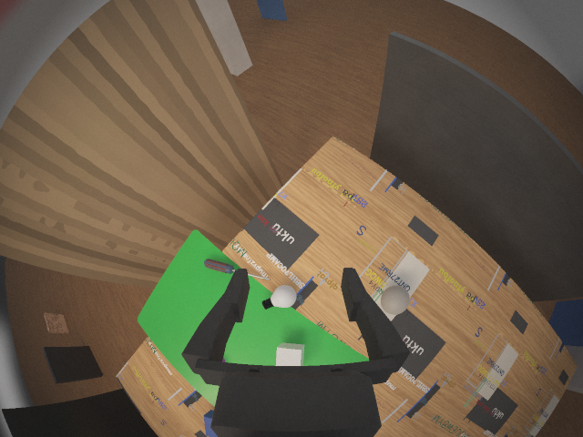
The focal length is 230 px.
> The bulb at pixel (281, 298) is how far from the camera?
285 millimetres.
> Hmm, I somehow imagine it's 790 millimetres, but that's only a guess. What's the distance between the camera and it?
285 millimetres.
